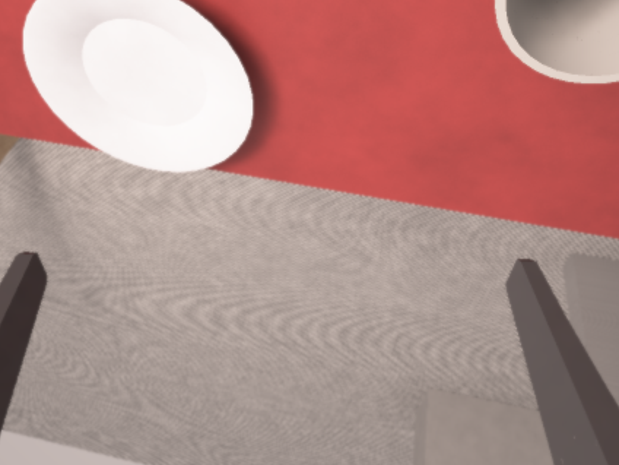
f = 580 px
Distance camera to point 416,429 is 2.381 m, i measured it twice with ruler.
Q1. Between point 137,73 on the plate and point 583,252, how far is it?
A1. Approx. 1.451 m

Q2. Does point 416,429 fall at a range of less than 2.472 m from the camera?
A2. Yep

